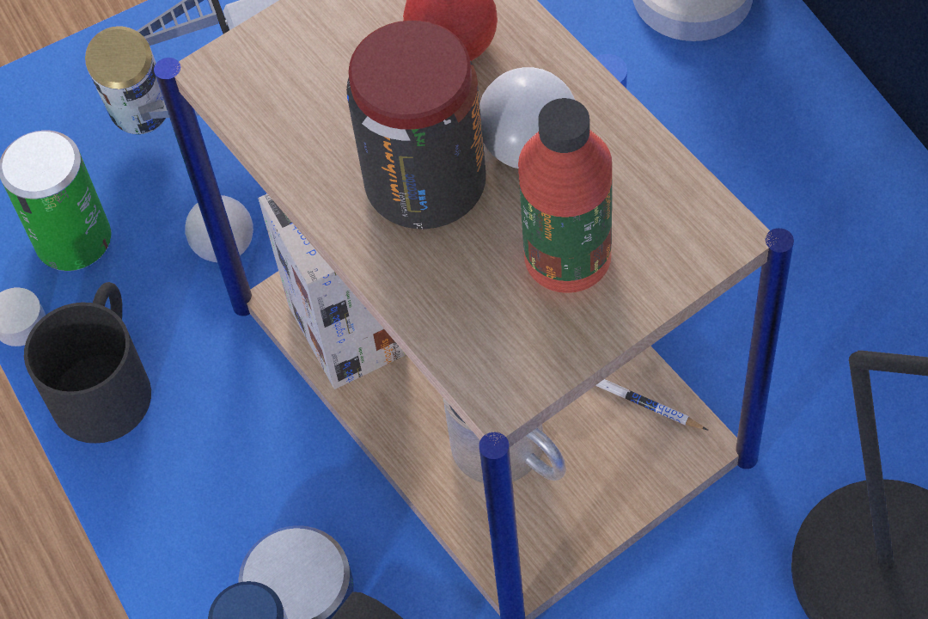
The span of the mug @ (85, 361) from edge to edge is 8 cm.
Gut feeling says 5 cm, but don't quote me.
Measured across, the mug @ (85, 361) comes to 8 cm.
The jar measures 8 cm across.
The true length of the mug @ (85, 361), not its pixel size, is 11 cm.
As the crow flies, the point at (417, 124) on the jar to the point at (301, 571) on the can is 45 cm.
